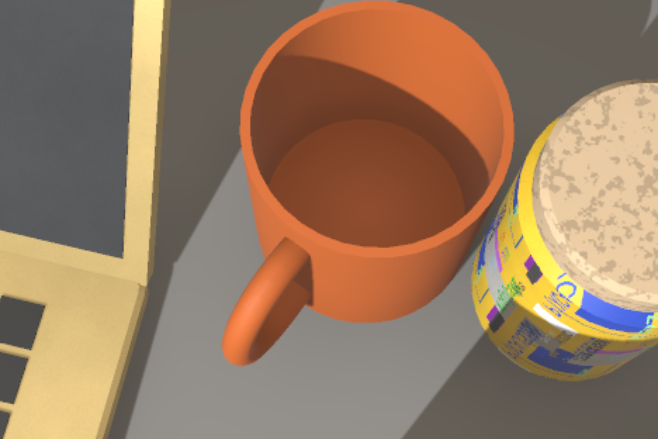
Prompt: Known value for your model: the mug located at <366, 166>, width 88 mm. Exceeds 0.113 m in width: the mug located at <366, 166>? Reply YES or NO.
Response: NO.

